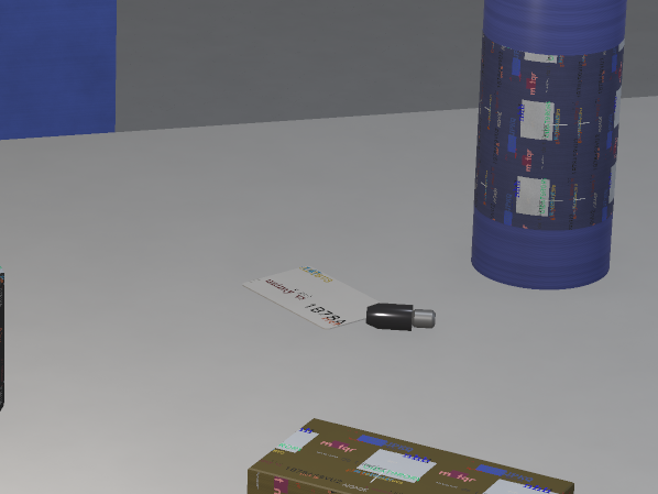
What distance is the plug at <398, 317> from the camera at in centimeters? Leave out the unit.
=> 230
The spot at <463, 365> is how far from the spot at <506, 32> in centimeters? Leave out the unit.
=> 21
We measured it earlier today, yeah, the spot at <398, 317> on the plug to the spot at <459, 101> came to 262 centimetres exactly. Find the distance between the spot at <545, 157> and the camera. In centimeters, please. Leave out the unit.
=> 234
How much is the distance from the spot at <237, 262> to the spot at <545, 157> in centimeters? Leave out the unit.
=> 21
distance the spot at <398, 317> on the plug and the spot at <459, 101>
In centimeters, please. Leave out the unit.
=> 262
